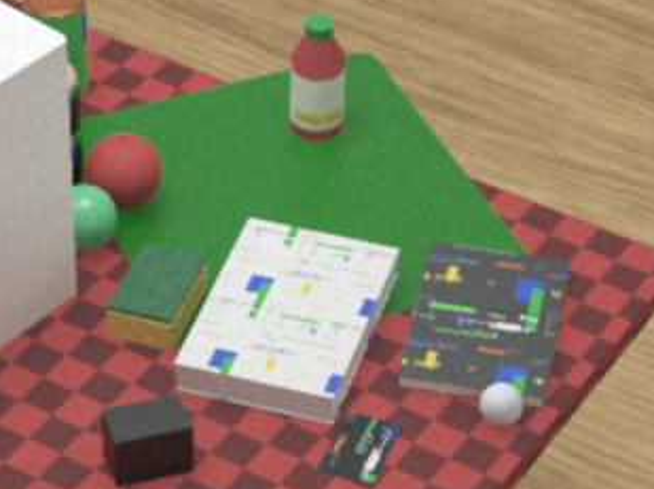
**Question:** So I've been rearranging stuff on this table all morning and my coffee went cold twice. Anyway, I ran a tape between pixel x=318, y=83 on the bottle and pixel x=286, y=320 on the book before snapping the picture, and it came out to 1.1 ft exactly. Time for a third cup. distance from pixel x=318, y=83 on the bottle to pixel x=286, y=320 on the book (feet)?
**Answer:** 1.1

